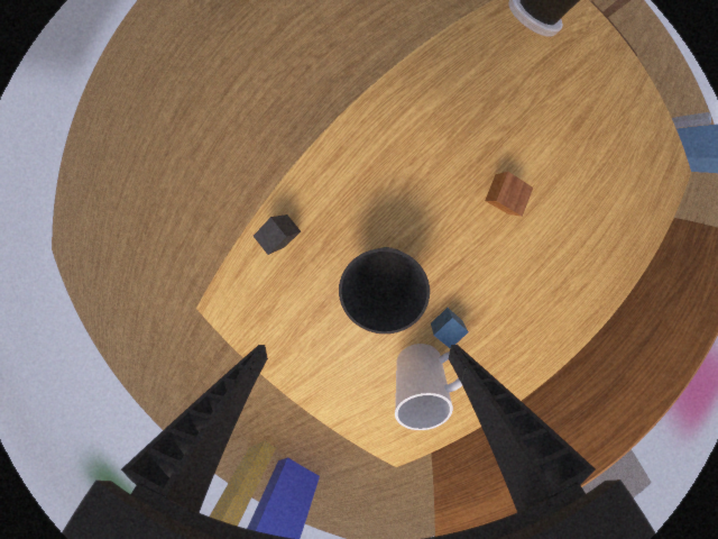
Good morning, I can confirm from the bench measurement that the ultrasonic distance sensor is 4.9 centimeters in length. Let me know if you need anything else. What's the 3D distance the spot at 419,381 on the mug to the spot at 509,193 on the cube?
22.9 centimeters

